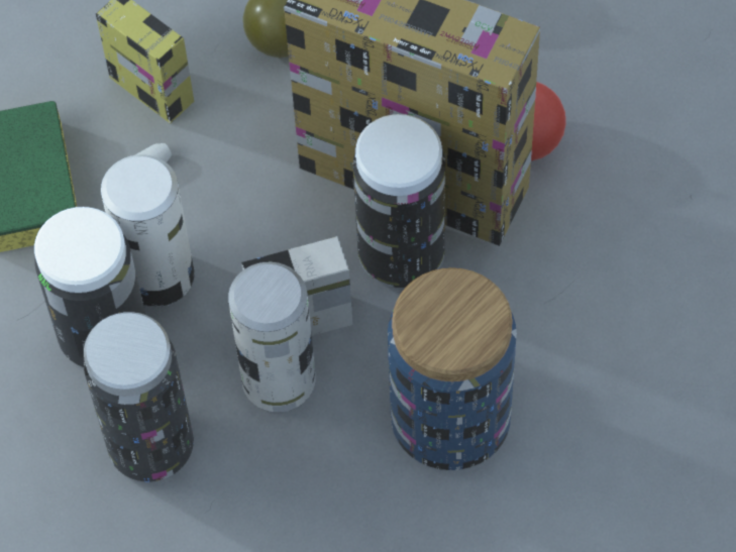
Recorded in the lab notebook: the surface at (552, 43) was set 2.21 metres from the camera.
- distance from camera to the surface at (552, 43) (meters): 2.21
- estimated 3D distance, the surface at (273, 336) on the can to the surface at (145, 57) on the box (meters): 0.34
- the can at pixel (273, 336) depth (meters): 1.9
